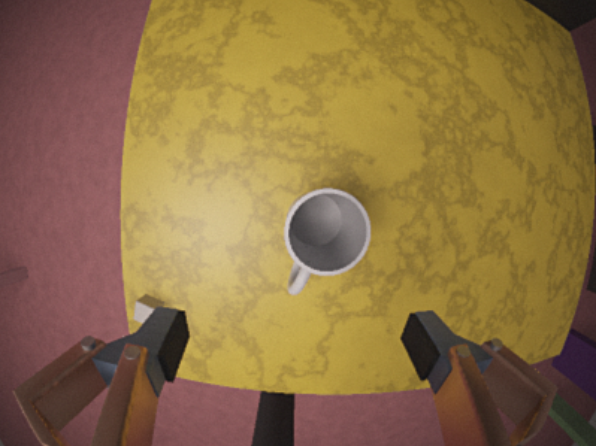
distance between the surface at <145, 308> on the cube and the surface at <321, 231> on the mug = 23.7 cm.
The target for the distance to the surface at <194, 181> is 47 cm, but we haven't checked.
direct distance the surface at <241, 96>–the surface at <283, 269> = 21.3 cm.
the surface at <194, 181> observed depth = 30 cm.
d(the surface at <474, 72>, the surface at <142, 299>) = 55.9 cm.
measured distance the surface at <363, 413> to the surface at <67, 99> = 218 cm.
